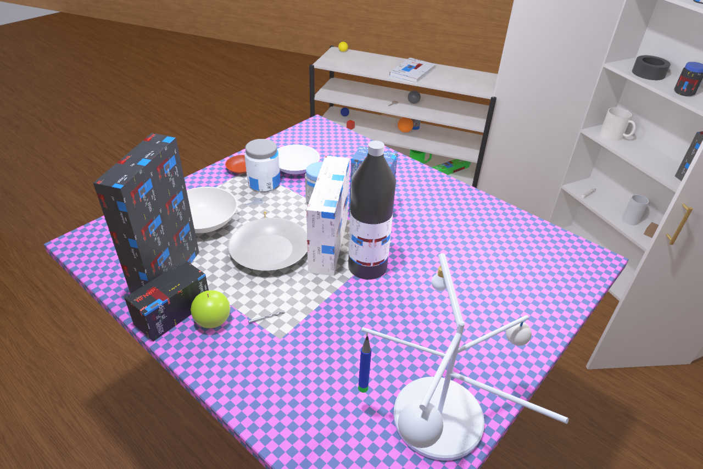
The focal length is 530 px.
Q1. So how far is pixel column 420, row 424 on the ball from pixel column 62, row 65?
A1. 4.271 m.

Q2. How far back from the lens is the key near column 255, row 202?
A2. 1.359 m.

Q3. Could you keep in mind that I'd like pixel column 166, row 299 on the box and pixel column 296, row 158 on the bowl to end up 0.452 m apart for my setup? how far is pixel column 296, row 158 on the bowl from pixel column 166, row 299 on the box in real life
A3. 0.655 m.

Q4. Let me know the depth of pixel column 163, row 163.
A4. 0.998 m.

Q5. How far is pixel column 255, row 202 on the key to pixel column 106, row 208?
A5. 0.469 m.

